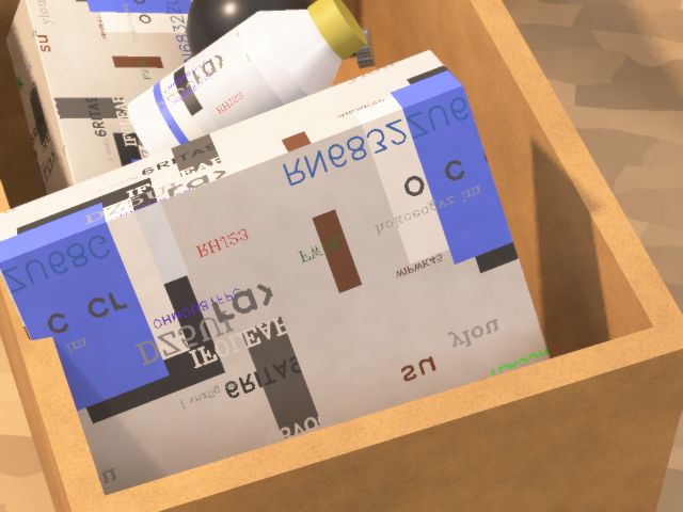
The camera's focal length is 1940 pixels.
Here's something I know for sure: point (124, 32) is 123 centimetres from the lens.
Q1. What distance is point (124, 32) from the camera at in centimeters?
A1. 123 centimetres

